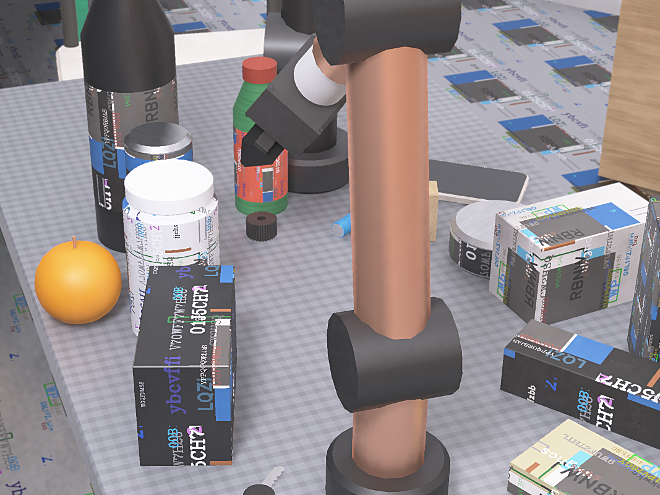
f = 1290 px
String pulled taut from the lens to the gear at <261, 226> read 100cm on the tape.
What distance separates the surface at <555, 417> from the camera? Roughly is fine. 82cm
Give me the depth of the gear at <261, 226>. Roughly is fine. 100cm
